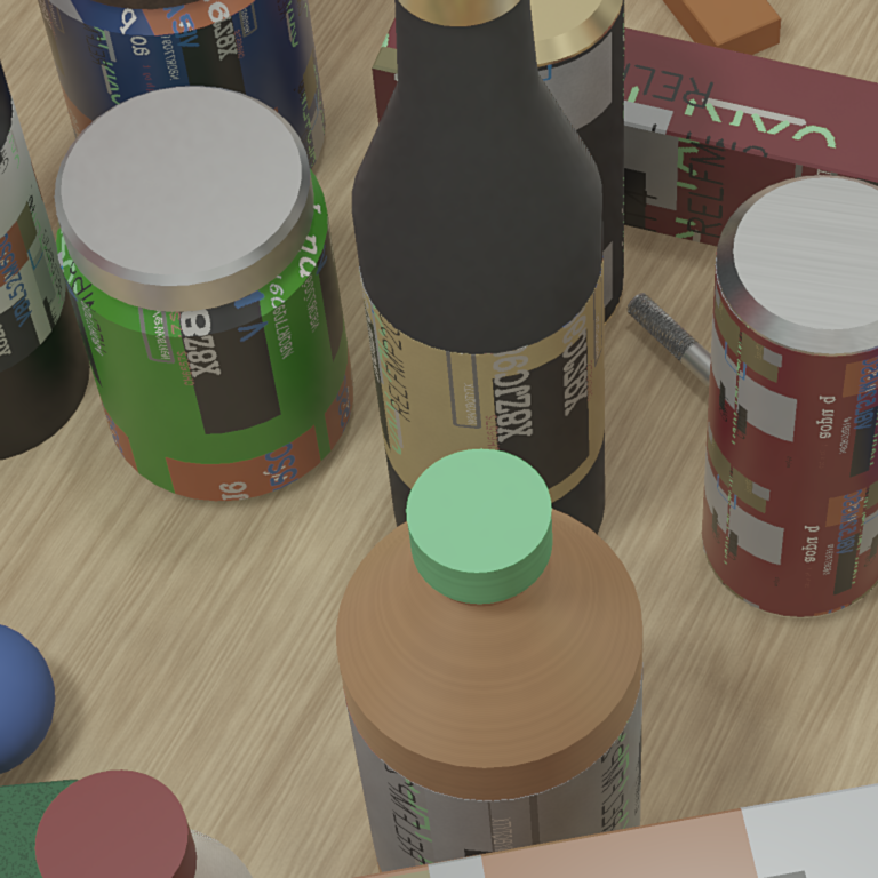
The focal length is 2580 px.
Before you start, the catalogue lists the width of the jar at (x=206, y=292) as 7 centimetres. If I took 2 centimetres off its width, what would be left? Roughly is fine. That comes to 5 centimetres.
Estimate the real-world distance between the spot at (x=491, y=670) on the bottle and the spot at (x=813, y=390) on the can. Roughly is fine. I get 12 centimetres.
